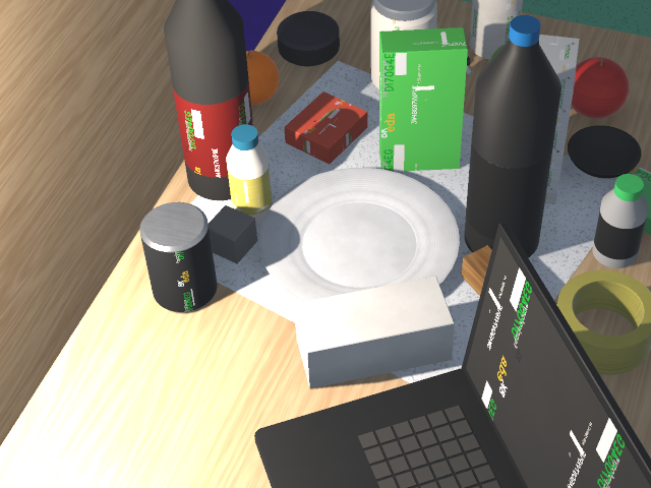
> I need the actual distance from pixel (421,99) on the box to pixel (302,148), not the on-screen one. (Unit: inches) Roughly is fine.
About 7 inches apart.
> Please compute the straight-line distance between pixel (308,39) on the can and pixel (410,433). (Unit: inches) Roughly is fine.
Close to 25 inches.
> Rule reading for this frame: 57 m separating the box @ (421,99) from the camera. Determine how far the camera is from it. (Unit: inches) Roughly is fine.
Roughly 57 inches. The 57 m figure must have the wrong number or unit.
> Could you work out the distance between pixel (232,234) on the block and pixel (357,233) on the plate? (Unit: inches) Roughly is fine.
roughly 6 inches
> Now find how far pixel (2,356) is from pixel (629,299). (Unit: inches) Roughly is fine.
That's roughly 34 inches.
